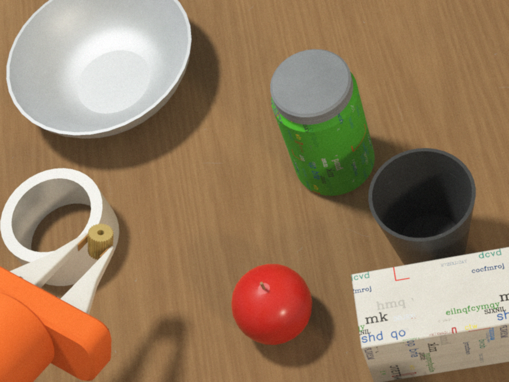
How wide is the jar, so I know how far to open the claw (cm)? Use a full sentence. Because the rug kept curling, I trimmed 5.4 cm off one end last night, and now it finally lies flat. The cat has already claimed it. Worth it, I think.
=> Width-wise, the jar comes in at 7.2cm.
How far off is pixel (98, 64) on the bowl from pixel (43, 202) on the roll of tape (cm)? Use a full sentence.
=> The Euclidean distance from pixel (43, 202) on the roll of tape to pixel (98, 64) on the bowl measures 16.9cm.
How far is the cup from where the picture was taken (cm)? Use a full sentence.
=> In camera coordinates, the cup has a depth of 102.3cm.
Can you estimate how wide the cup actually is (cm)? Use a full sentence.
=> The width of the cup is 8.3cm.
